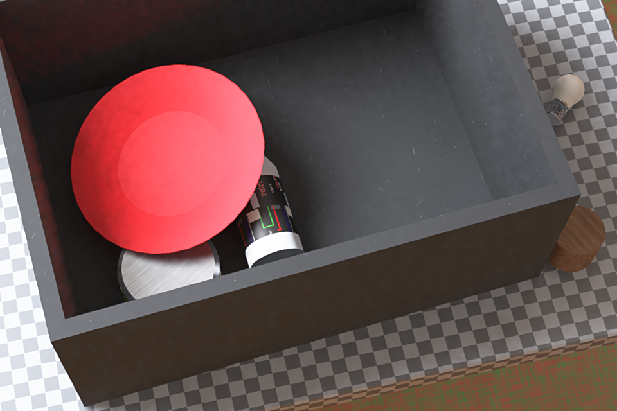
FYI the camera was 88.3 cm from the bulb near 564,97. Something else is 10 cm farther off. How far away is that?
98.3 cm
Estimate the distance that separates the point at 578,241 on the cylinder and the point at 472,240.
11.5 cm
